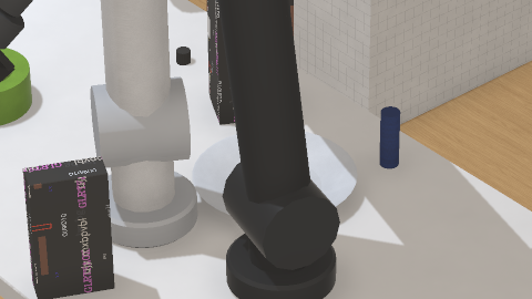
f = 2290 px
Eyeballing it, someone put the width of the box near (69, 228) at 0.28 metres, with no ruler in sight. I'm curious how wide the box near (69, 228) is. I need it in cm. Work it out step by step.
Distance: about 249.3 cm
Opposite edges: (28, 232), (109, 225)
Size in the image = sqrt((109 - 28)^2 + (232 - 225)^2) = 81 px
Physical size = distance * size in the image / focal length = 249.3 * 81 / 2290 = 8.8 cm
